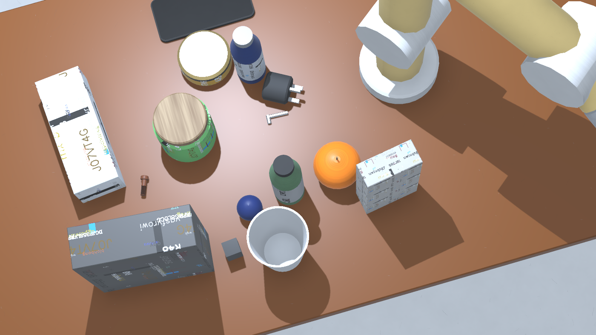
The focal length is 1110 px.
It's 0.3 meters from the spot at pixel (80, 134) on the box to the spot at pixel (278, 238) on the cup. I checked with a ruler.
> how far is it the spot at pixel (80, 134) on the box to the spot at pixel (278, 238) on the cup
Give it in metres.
No need to estimate: it's 0.3 meters.
